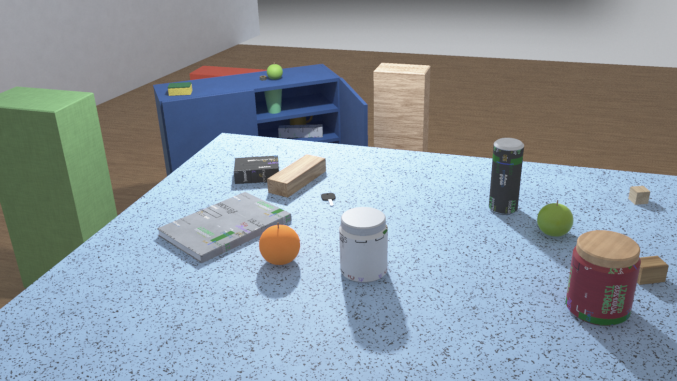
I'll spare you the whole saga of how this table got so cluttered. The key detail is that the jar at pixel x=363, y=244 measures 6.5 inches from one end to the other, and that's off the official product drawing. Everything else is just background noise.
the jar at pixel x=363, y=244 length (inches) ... 6.5
